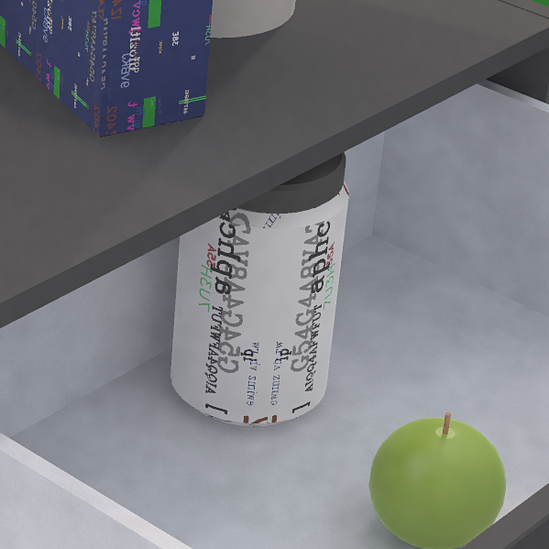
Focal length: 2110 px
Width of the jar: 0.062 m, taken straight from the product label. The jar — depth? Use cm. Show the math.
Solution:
True span = 6.2 cm, as given
Edge pixels: (177, 275), (336, 294)
Apparent span = √((336 - 177)² + (294 - 275)²) = 160 px
Depth = focal length · true span / apparent span = 2110 · 6.2 / 160 = 81.8 cm
